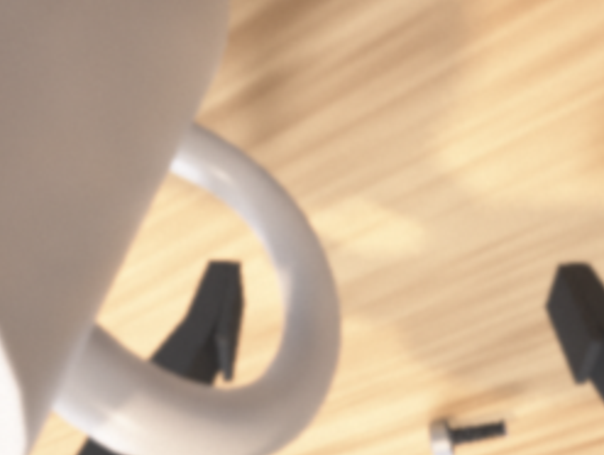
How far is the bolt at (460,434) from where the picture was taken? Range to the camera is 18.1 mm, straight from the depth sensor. It looks closer to 18.1 centimetres, so I'd double-check that 18.1 mm.
